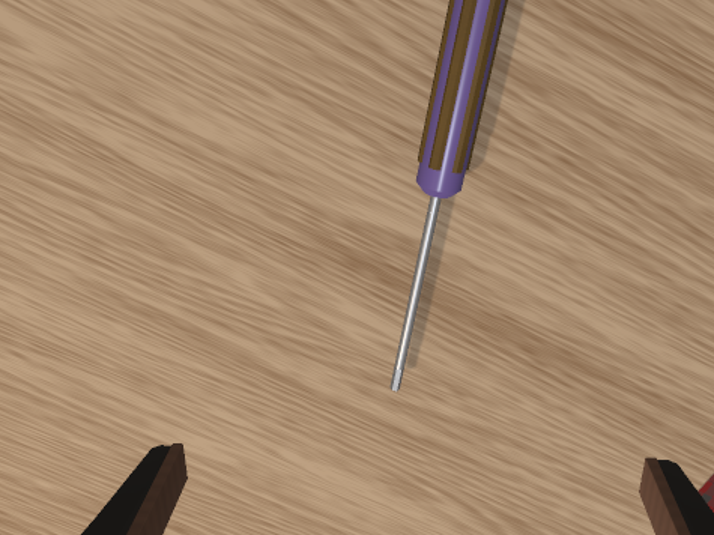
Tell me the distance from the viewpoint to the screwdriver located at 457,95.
Close to 9.2 inches.
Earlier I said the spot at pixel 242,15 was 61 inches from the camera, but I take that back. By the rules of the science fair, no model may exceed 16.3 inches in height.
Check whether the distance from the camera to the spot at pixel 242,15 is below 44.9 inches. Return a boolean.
true
